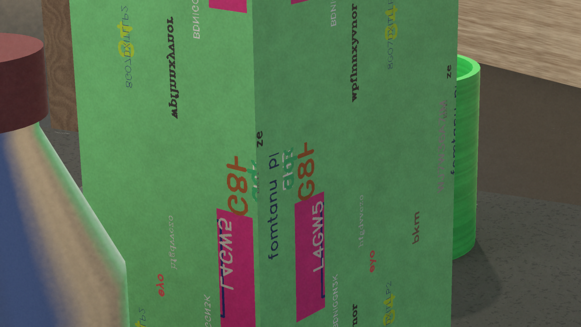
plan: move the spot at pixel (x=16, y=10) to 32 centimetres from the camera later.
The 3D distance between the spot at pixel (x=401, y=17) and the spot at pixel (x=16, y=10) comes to 310 centimetres.
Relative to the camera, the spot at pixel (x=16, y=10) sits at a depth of 334 centimetres.
